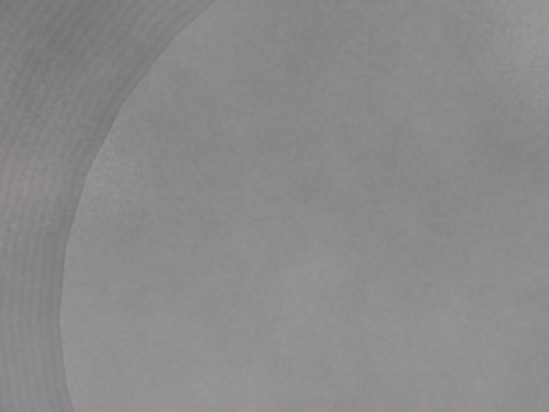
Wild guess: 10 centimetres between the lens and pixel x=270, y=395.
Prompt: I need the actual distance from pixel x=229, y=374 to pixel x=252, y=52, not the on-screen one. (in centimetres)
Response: about 4.8 centimetres

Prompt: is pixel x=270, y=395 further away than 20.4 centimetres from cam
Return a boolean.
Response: false

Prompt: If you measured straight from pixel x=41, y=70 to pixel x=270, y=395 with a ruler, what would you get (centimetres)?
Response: about 5.8 centimetres

